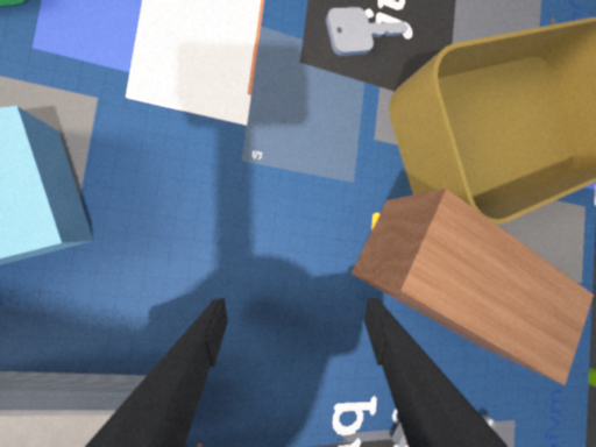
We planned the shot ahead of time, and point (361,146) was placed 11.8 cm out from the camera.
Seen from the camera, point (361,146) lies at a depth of 11.8 cm.
